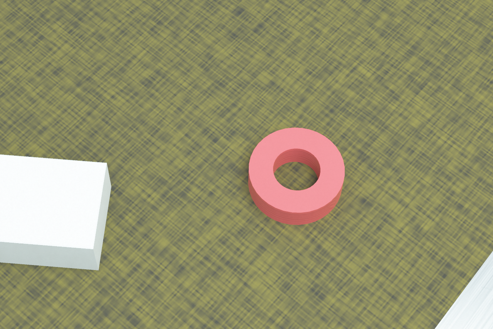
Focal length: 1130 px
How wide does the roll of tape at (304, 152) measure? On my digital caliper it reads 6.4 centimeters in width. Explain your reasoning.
True size ~ 6.4 cm (given)
No estimate is needed, so the answer is 6.4 cm.
